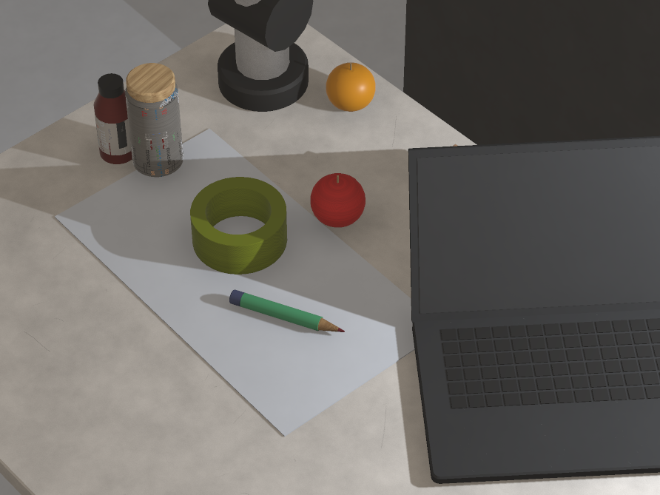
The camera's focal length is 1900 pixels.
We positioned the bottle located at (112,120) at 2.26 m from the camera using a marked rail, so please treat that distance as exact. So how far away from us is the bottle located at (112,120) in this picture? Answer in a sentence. The camera is 2.26 m from the bottle located at (112,120).
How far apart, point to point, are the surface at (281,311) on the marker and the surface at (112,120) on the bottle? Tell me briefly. Straight line: 0.33 m.
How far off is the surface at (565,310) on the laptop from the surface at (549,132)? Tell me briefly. 0.6 m
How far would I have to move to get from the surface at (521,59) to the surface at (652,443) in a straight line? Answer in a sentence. It comes to 0.79 m.
